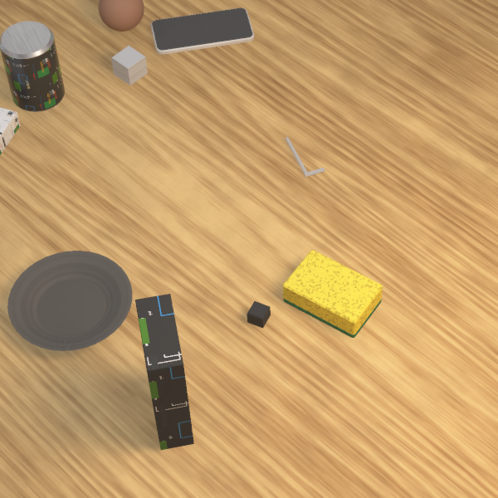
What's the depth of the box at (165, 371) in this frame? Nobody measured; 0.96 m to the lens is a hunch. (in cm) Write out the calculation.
Real span ~ 3.7 cm
Edge pixels: (148, 374), (183, 368)
Apparent span = sqrt((183 - 148)**2 + (374 - 368)**2) = 36 px
Focal length ~ 1250 px
Distance from the camera = focal length * real span / apparent span = 1250 * 3.7 / 36 = 128.5 cm
